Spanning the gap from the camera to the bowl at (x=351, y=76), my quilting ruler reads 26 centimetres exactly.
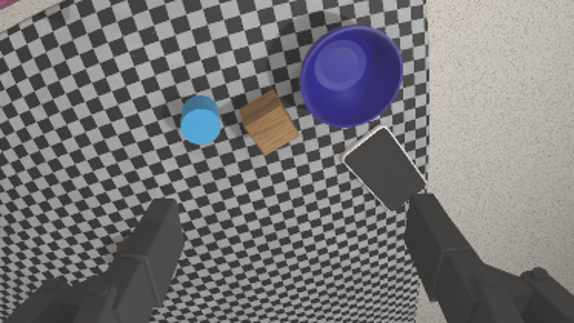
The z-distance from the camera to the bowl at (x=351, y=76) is 26 centimetres.
